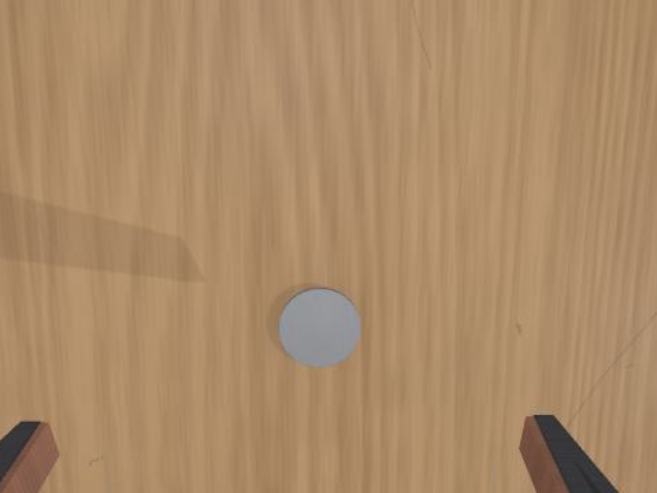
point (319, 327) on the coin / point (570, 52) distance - 108 mm
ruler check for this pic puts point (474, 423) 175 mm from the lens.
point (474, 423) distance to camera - 175 mm
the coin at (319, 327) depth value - 165 mm
